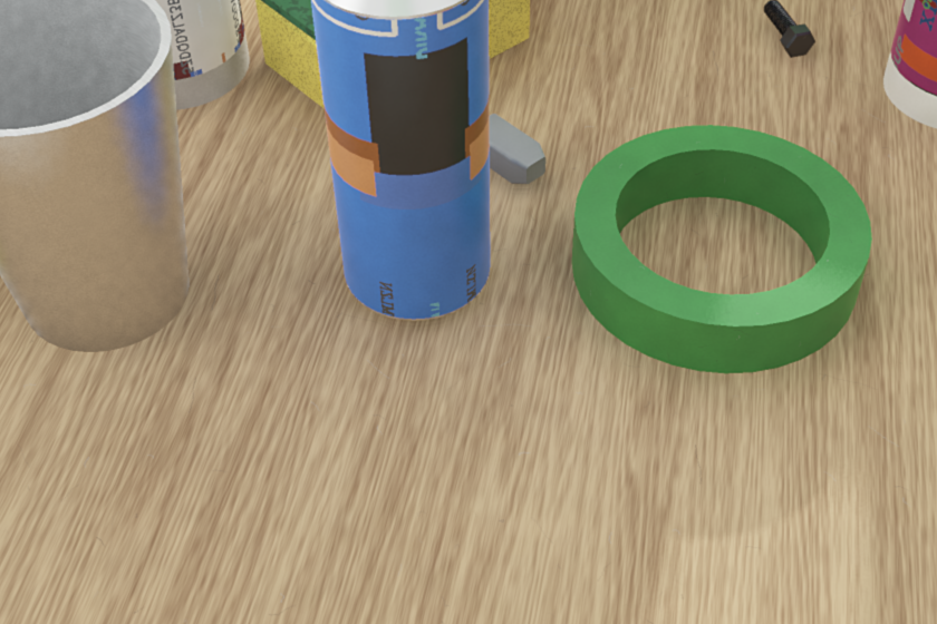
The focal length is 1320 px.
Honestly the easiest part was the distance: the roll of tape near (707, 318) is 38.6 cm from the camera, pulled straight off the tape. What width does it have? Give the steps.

Distance = 38.6 cm (from the question)
Opposite edges: (573, 231), (864, 267)
Apparent size = √((864 − 573)² + (267 − 231)²) = 293 px
True size = distance × apparent size / focal length = 38.6 × 293 / 1320 = 8.6 cm
